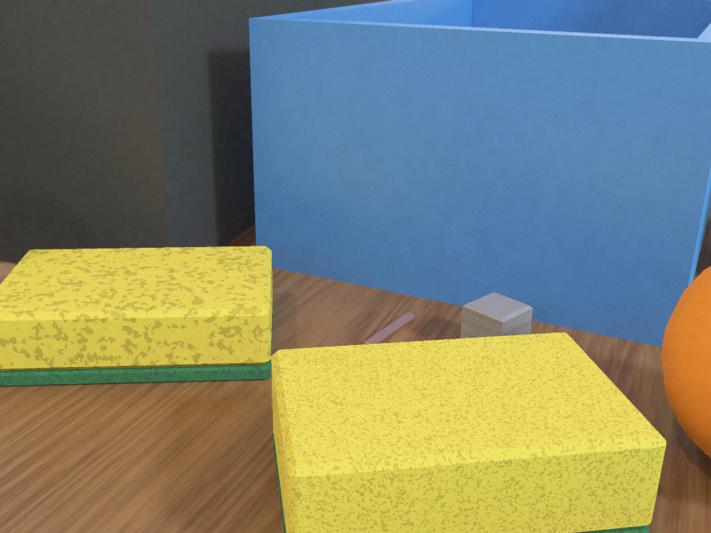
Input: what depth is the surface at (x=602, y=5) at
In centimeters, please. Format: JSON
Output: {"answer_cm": 56}
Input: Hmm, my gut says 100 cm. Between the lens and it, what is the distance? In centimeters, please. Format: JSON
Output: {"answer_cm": 56}
